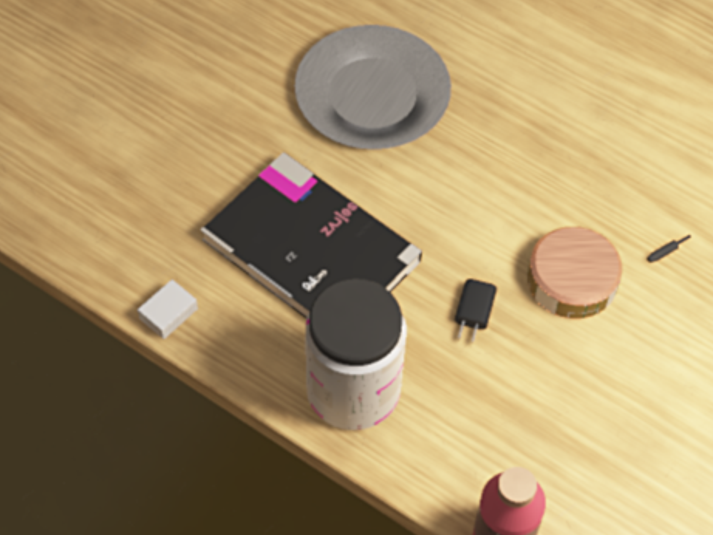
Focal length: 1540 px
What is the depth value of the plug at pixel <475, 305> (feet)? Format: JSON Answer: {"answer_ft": 4.6}
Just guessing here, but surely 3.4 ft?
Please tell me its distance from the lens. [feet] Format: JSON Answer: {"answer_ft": 4.6}
